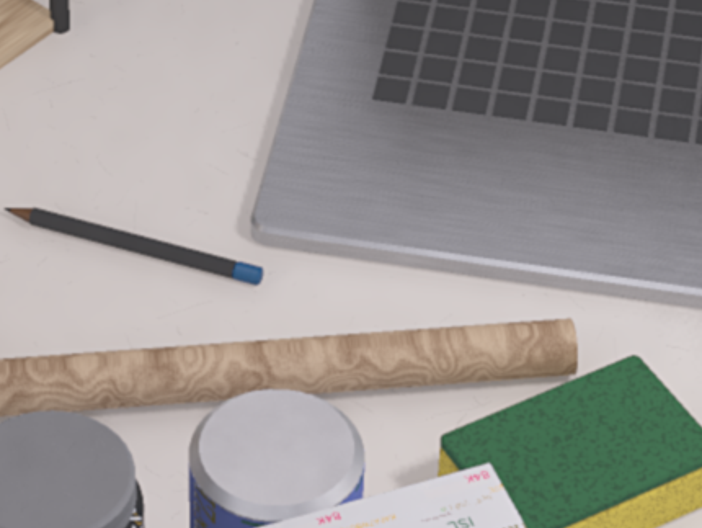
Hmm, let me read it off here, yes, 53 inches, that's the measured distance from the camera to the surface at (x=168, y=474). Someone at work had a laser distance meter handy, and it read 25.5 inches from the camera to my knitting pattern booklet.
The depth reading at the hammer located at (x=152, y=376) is 53.4 inches.
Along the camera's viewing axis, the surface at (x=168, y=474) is 53 inches out.
